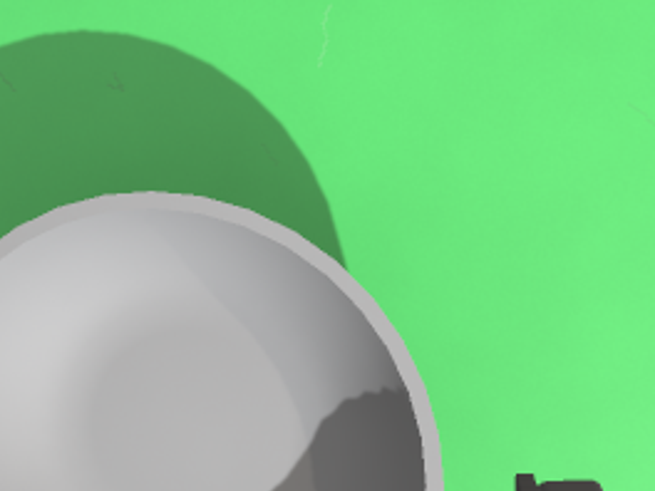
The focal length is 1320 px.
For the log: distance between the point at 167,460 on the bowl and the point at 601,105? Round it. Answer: 11 cm.
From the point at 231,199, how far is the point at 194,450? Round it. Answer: 5 cm.
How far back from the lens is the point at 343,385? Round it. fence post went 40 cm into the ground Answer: 25 cm.
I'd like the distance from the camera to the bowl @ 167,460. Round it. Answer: 26 cm.
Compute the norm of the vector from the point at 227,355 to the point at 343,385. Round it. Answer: 2 cm.
